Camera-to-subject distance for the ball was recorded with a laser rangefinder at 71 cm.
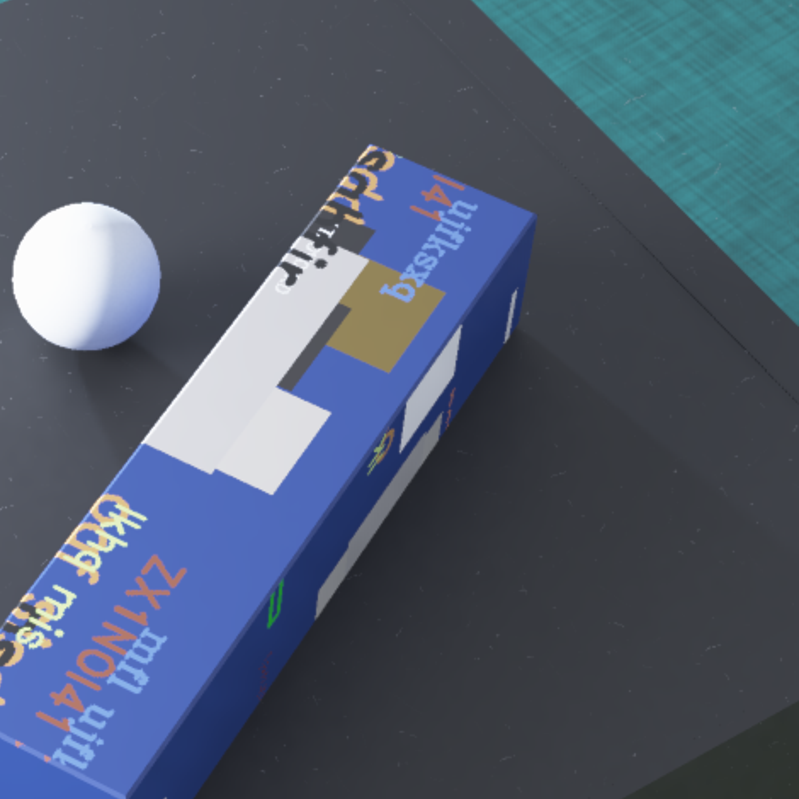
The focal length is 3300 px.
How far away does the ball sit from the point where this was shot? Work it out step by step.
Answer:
Depth = 71.0 cm (from the question)
No estimate is needed, so the answer is 71.0 cm.
